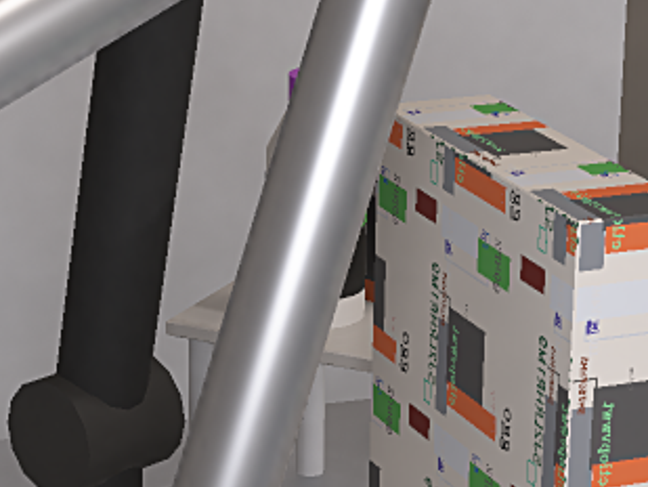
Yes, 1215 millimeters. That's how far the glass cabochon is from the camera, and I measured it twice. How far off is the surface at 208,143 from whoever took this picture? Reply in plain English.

The camera sees the surface at 208,143 at a depth of 1775 millimeters.

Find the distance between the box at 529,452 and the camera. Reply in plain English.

Measured from the camera, the box at 529,452 is 1155 millimeters away.

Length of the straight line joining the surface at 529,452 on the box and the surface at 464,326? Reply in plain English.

Going straight from the surface at 529,452 on the box to the surface at 464,326 covers 73 millimeters.

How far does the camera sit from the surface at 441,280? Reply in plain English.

The depth of the surface at 441,280 is 1217 millimeters.

